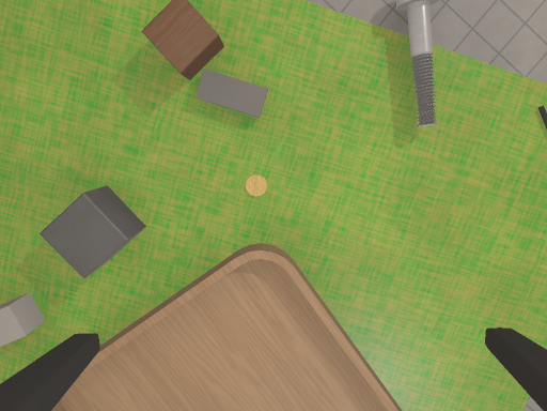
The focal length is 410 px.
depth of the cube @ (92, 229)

The camera sees the cube @ (92, 229) at a depth of 29.6cm.

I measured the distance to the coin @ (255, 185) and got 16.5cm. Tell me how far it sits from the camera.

Relative to the camera, the coin @ (255, 185) sits at a depth of 16.5cm.

